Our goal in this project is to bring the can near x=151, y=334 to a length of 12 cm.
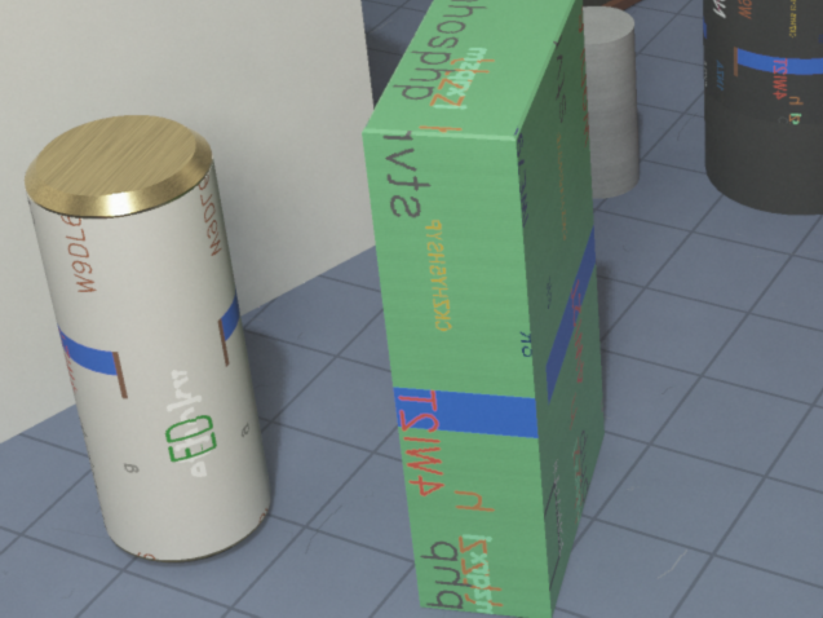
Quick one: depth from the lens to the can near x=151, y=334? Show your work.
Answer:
True span ≈ 13.9 cm
Opposite edges: (106, 117), (209, 557)
Apparent span = √((209 − 106)² + (557 − 117)²) = 452 px
Focal length ≈ 2040 px
Distance = focal length × true span ÷ apparent span = 2040 × 13.9 ÷ 452 = 62.7 cm
